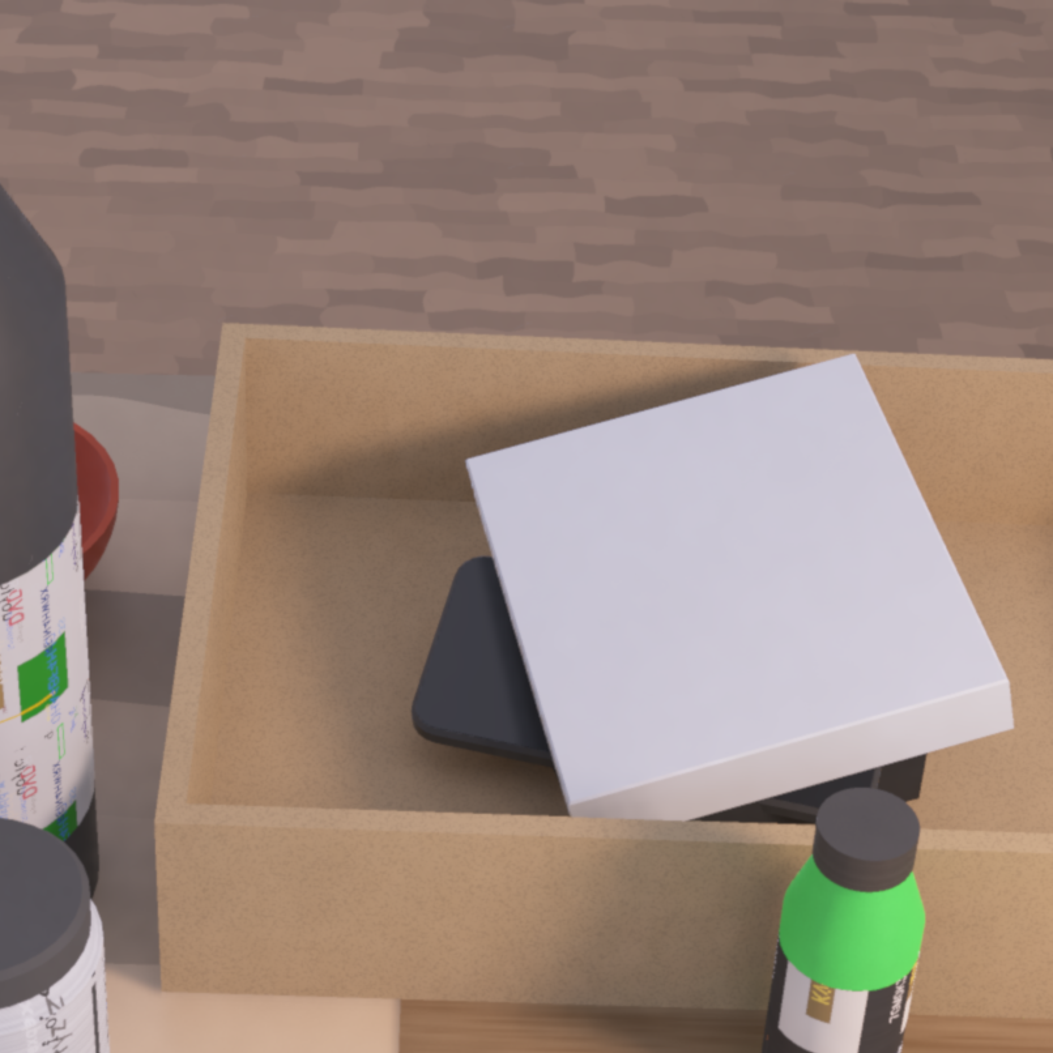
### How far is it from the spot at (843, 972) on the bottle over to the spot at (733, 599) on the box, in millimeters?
167 mm

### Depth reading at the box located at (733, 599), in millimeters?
1025 mm

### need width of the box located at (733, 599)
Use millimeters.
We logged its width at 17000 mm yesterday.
About 144 mm, going by the photo. Is 17000 mm a typo?

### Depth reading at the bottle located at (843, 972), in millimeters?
902 mm

